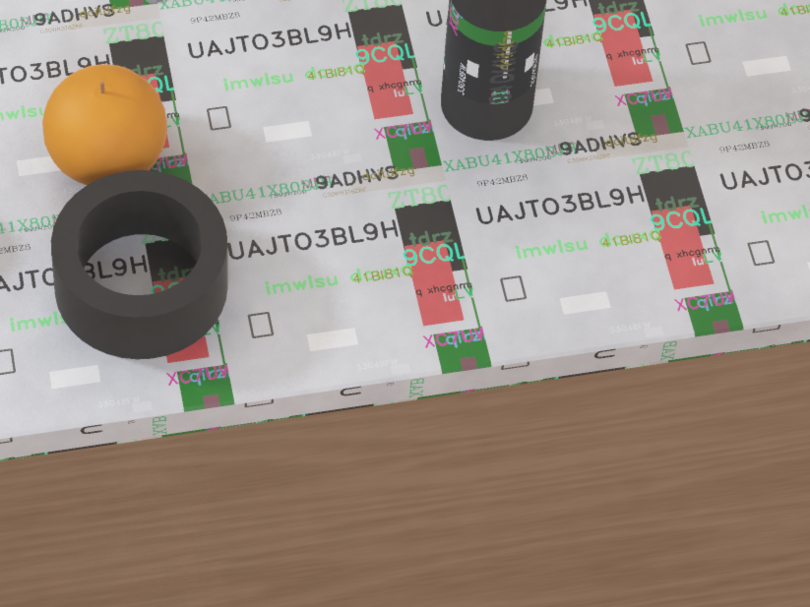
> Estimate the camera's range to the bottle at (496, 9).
193 cm
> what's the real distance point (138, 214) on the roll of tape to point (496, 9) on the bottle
26 cm
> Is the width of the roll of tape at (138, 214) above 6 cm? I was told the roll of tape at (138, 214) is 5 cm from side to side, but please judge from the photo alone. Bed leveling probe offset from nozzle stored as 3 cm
yes
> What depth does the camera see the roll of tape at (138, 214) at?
198 cm
